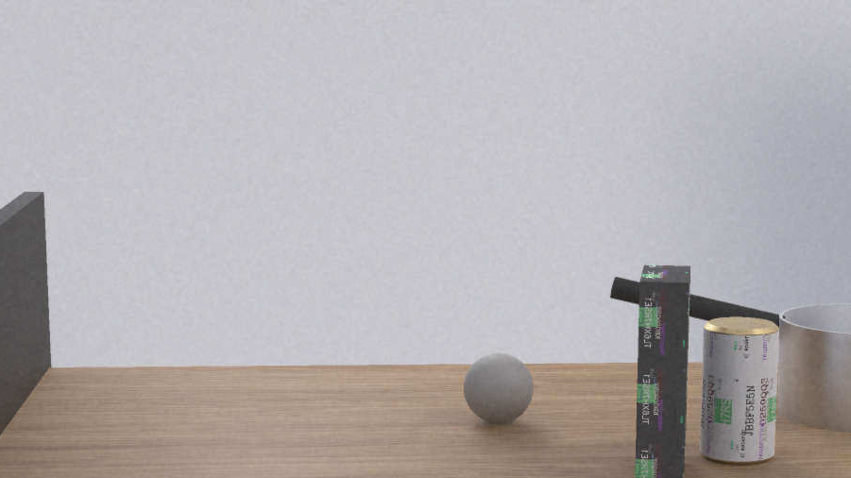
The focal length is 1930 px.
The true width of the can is 0.06 m.
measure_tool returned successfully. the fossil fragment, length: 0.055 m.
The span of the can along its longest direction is 0.13 m.
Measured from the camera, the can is 1.68 m away.
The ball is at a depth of 1.81 m.
